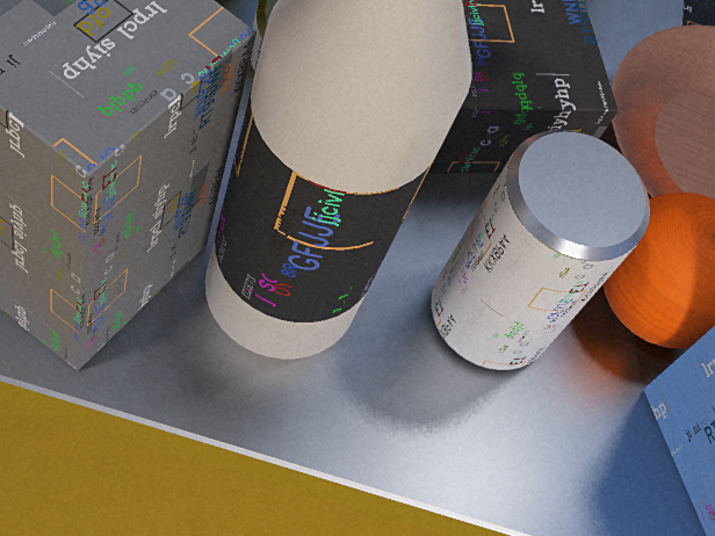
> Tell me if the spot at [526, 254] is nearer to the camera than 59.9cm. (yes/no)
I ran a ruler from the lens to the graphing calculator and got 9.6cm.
yes
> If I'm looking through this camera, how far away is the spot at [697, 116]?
roughly 69cm
